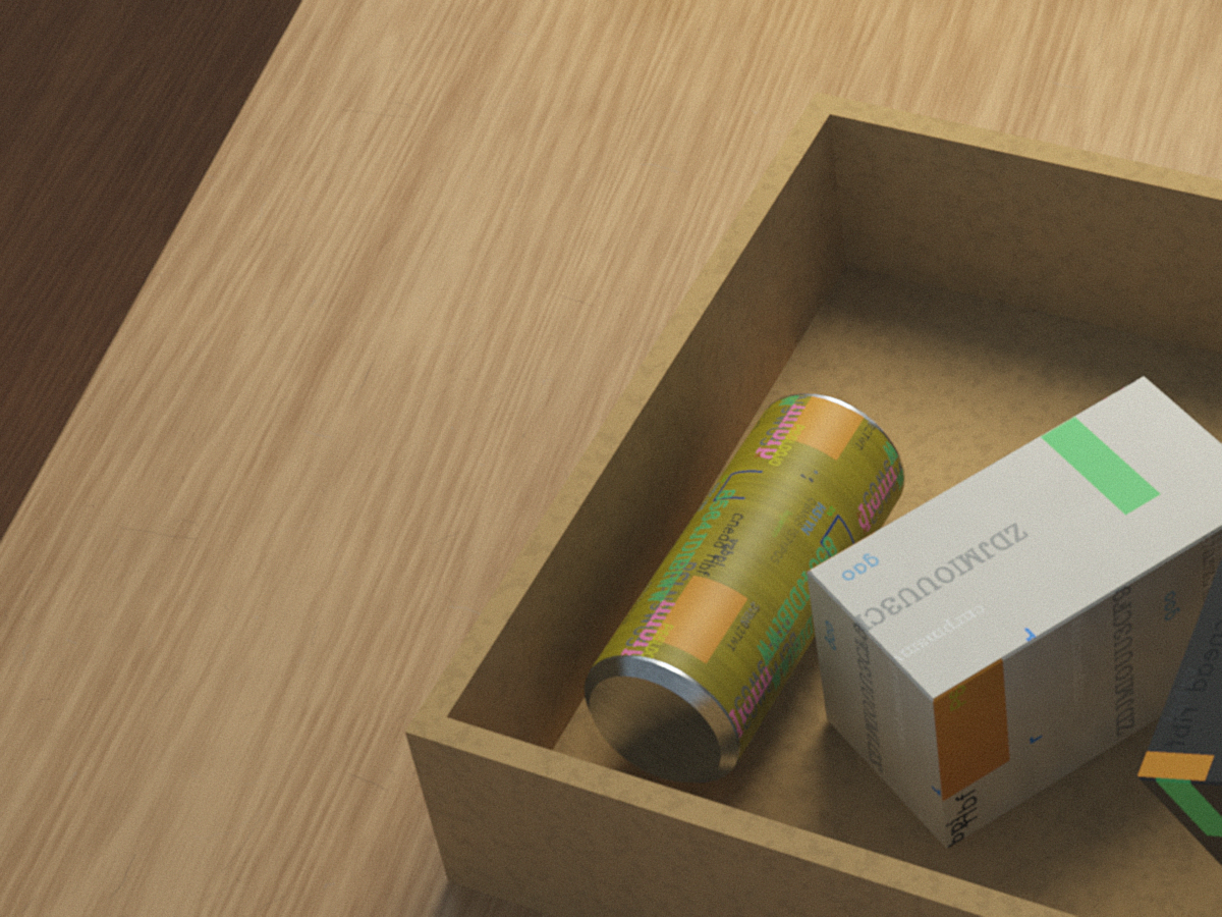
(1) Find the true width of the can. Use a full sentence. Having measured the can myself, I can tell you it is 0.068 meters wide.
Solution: The width across the can works out to 0.068 meters.
